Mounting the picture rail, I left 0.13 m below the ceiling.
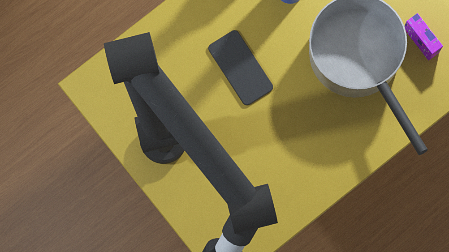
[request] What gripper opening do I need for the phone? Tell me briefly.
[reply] Approximately 0.07 m.
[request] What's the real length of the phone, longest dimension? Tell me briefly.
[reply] That's around 0.15 m.
